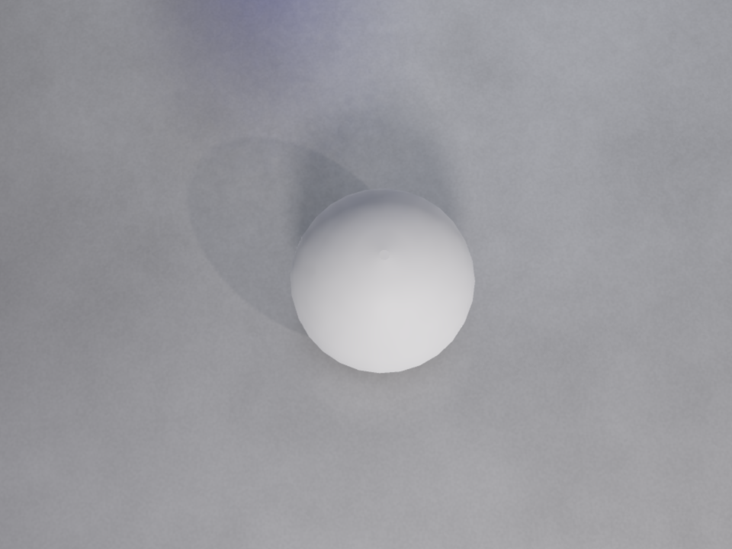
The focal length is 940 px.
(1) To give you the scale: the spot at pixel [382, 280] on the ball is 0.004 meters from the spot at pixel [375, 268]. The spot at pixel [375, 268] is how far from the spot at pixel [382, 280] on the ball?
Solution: 0.004 meters
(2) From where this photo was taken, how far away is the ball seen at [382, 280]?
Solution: 0.253 meters
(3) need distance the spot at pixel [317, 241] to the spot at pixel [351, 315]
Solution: 0.024 meters
